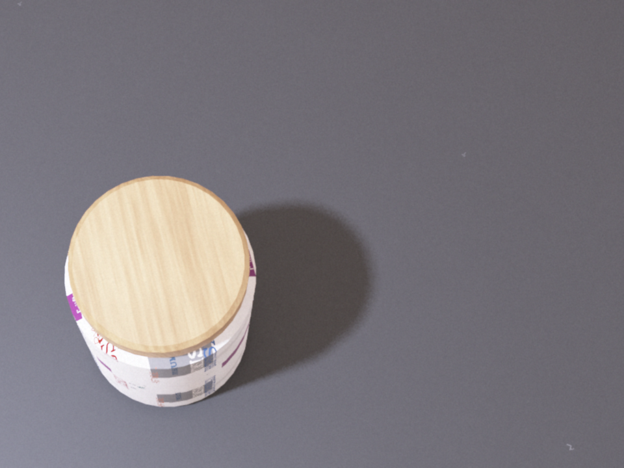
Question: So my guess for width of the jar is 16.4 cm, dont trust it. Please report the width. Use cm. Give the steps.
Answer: Distance from the camera: about 46.6 cm
Edges: (65, 275), (252, 305)
Size in pixels = sqrt((252 - 65)^2 + (305 - 275)^2) = 189 px
Focal length: about 1280 px
Actual size = distance from the camera * size in pixels / focal length = 46.6 * 189 / 1280 = 6.9 cm
